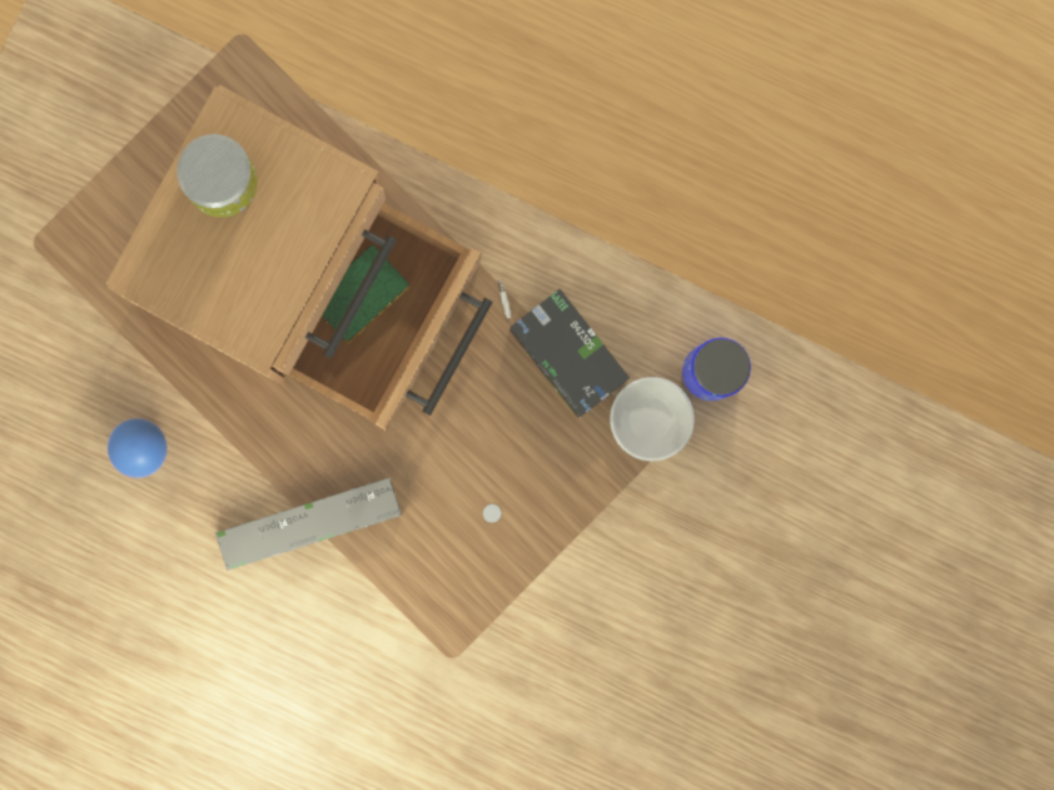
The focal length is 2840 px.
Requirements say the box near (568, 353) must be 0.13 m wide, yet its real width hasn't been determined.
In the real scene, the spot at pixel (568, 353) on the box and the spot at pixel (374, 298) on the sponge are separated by 0.23 m, point to point.
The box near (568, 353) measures 0.07 m across.
